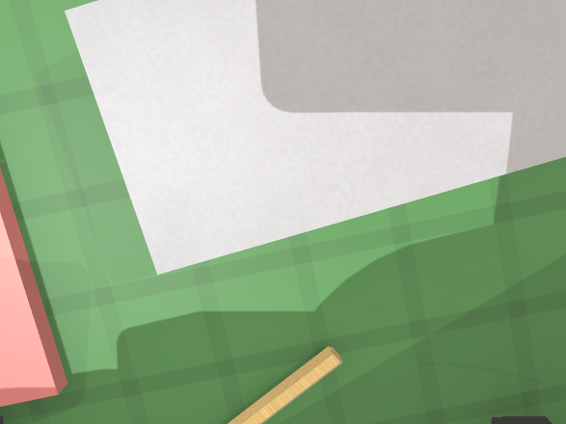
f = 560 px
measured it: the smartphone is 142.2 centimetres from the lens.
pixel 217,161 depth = 8.5 centimetres.
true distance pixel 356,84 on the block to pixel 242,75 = 1.7 centimetres.
